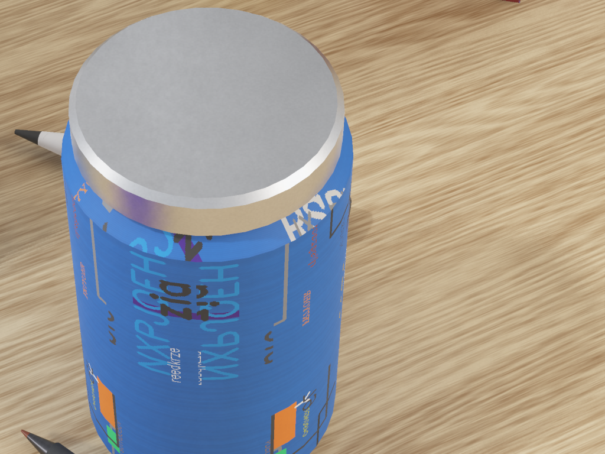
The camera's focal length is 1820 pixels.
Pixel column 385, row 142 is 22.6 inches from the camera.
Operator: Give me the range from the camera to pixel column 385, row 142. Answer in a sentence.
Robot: Along the camera's viewing axis, pixel column 385, row 142 is 22.6 inches out.
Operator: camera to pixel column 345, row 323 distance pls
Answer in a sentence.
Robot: The camera sees pixel column 345, row 323 at a depth of 20.8 inches.
